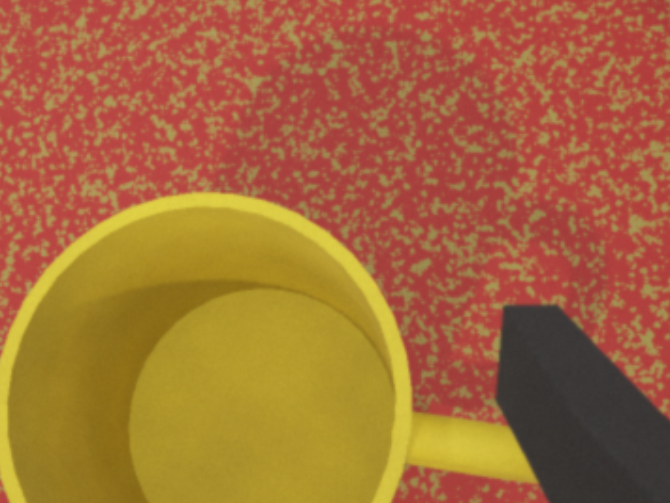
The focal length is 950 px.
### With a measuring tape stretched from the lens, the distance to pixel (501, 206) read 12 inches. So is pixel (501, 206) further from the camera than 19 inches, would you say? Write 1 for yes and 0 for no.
0

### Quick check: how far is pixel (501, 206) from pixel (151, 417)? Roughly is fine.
5 inches

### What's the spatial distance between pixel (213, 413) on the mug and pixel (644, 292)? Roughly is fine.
5 inches

